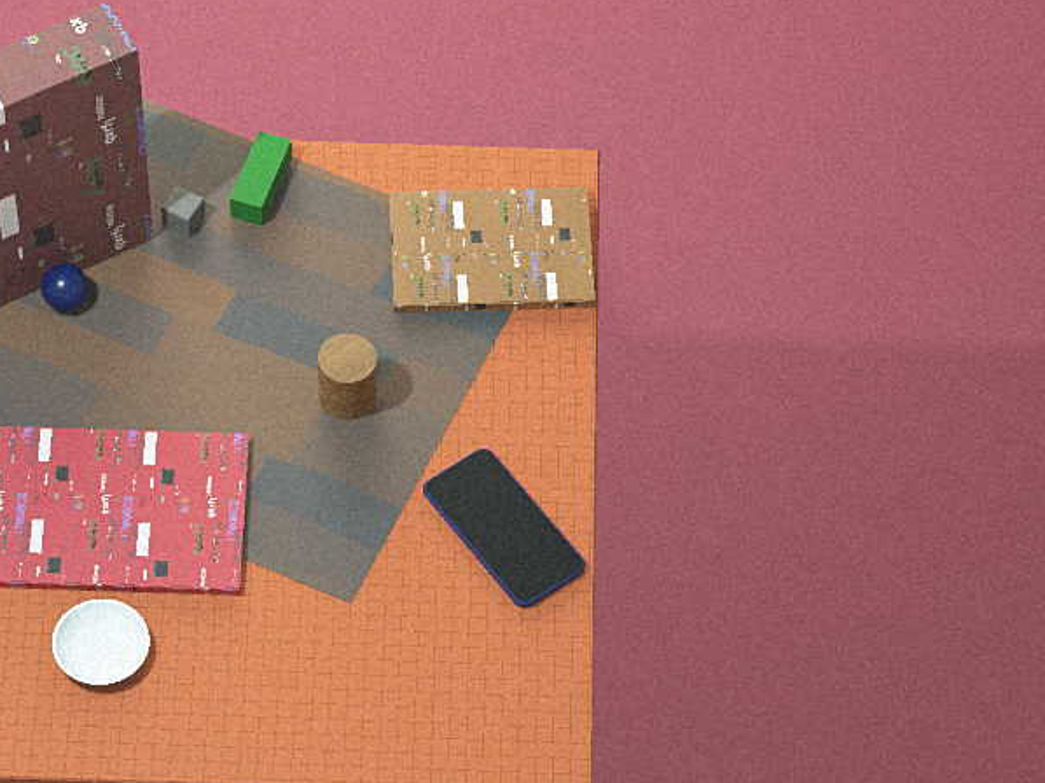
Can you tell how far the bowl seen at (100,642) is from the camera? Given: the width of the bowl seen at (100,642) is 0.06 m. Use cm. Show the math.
True size = 6.0 cm (from the question)
Opposite edges: (53, 642), (147, 642)
Size in pixels = 147 - 53 = 94 px
Focal length: about 4150 px
Depth = focal length * true size / size in pixels = 4150 * 6.0 / 94 = 264.9 cm
